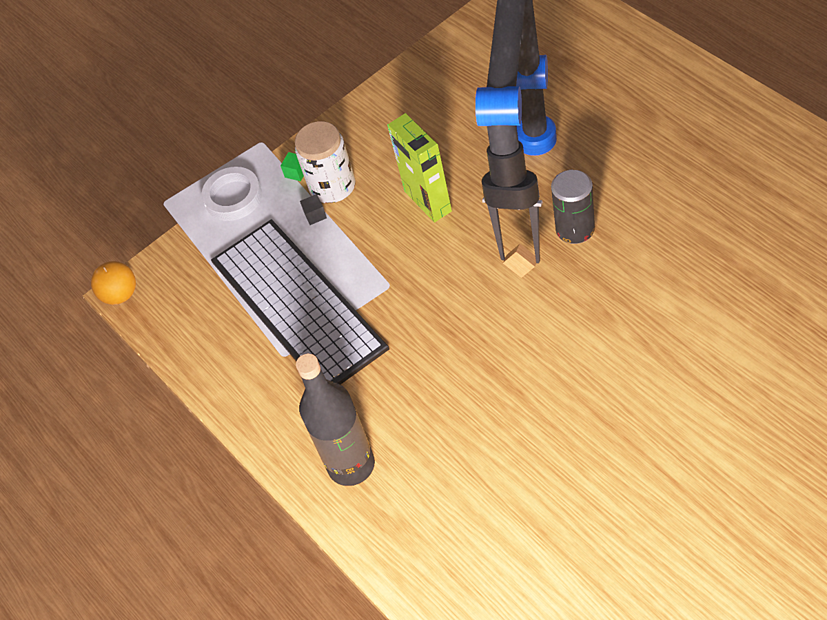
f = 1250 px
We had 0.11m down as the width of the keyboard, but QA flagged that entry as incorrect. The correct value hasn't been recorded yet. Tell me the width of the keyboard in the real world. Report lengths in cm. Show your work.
Distance ≈ 210.0 cm
Endpoints: (271, 331), (326, 279)
Apparent size = √((326 - 271)² + (331 - 279)²) = 76 px
Real size = distance × apparent size / focal length = 210.0 × 76 / 1250 = 12.8 cm
